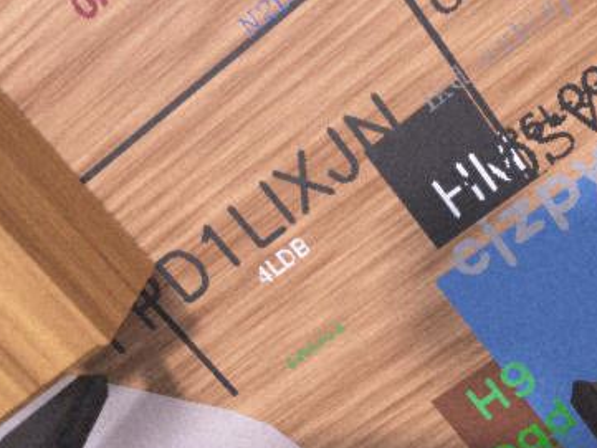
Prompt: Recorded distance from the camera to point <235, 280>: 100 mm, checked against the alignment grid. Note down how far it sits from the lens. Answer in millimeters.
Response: 100 mm

